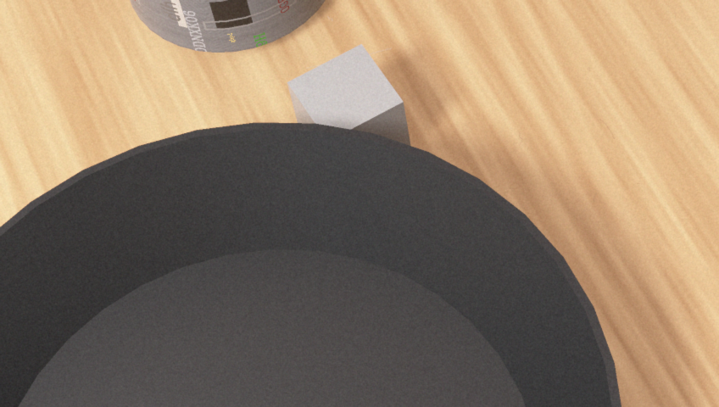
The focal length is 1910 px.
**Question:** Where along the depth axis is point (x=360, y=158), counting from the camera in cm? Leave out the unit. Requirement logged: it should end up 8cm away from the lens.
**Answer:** 65.7

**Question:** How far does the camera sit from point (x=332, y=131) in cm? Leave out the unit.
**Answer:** 65.7

